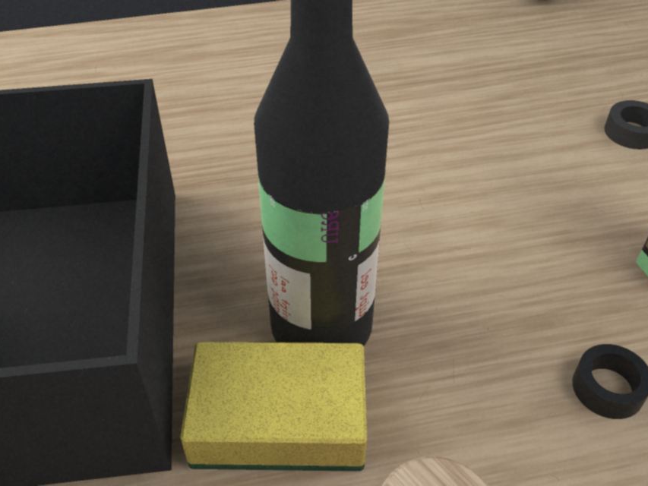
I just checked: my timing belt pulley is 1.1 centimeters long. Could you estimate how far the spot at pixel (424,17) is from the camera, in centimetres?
84.9

